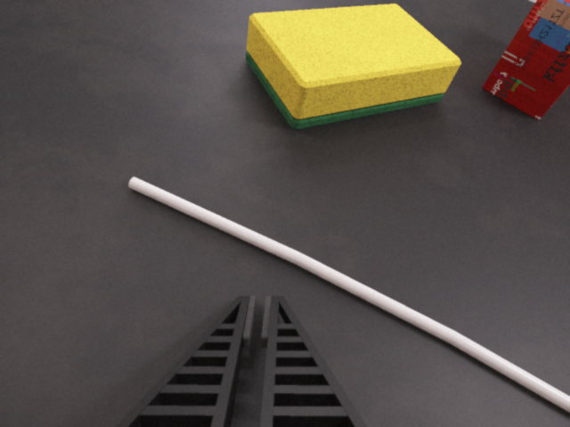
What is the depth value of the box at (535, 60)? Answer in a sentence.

The camera is separated from the box at (535, 60) by 24.6 centimeters.

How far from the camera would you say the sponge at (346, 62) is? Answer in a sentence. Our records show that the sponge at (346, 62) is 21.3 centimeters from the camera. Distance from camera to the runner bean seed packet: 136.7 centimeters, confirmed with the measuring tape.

The camera sees the sponge at (346, 62) at a depth of 21.3 centimeters.

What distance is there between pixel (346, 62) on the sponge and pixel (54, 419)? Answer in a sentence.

The vector from pixel (346, 62) on the sponge to pixel (54, 419) has a length of 19.7 centimeters.

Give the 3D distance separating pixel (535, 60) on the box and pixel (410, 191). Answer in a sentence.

The straight-line distance between pixel (535, 60) on the box and pixel (410, 191) is 12.9 centimeters.

